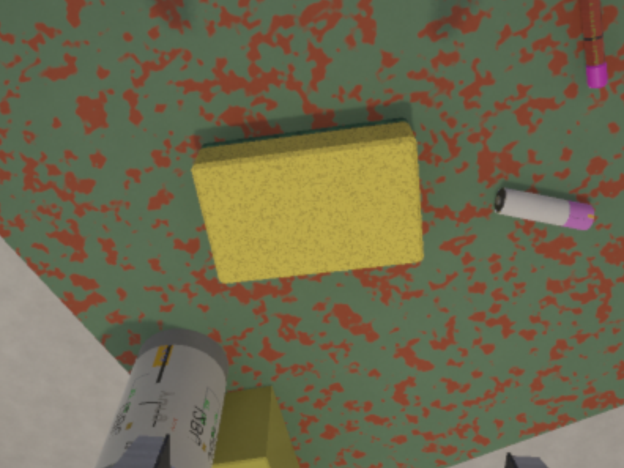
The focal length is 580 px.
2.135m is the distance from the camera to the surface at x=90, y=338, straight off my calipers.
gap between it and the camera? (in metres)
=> 2.135
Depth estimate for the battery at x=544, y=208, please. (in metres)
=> 0.42
